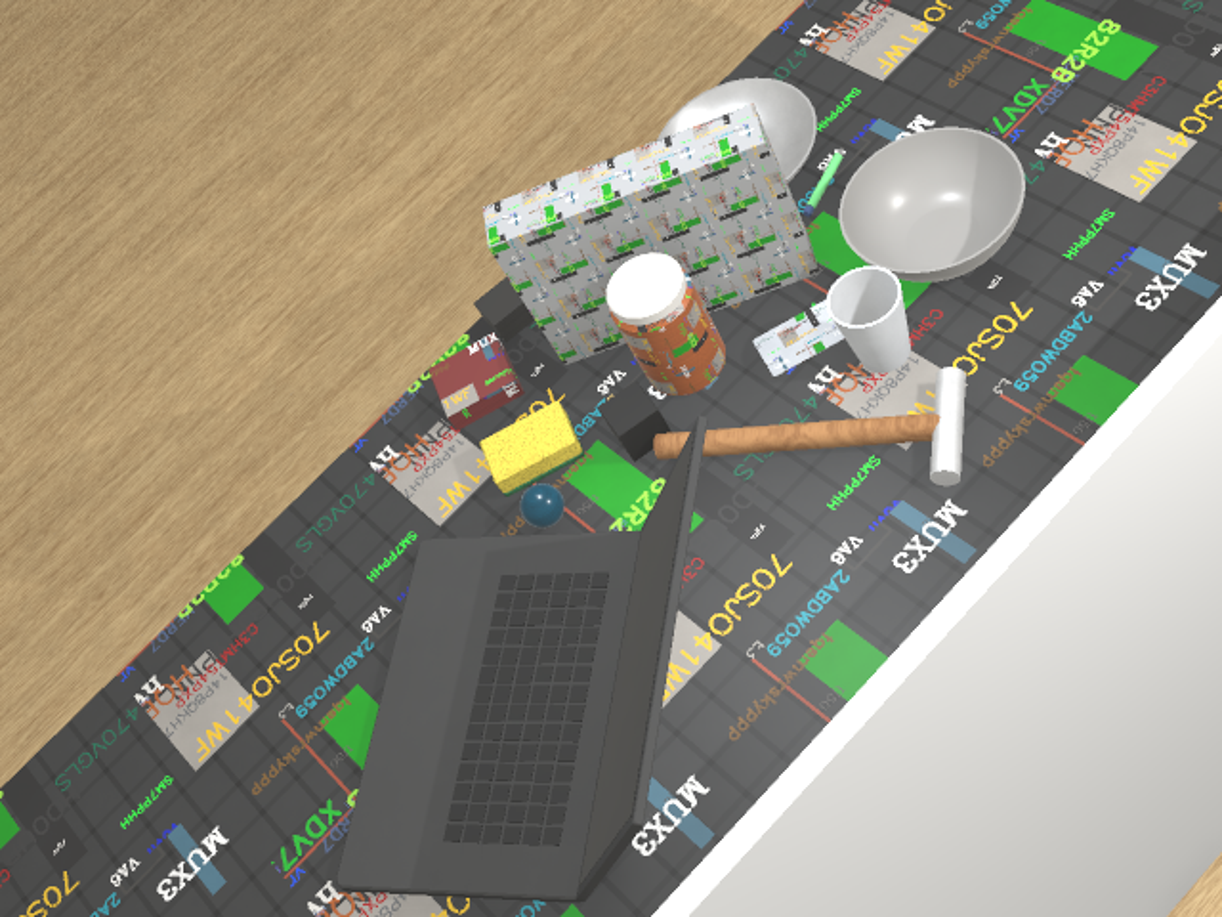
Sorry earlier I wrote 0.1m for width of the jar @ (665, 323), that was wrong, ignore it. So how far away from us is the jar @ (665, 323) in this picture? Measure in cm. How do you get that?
Real size: about 7.9 cm
Opposite edges: (629, 343), (703, 304)
Size in the image = sqrt((703 - 629)^2 + (343 - 304)^2) = 84 px
Focal length: about 1730 px
Depth = focal length * real size / size in the image = 1730 * 7.9 / 84 = 162.7 cm
